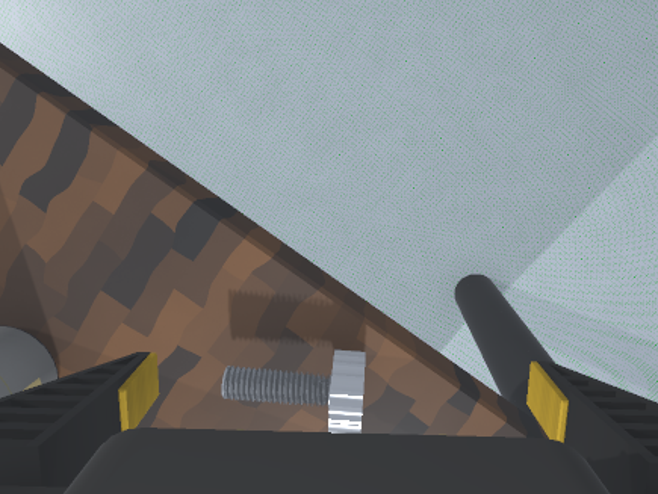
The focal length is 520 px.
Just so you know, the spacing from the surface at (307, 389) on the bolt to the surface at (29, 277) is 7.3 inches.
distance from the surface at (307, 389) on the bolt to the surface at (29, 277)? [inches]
7.3 inches

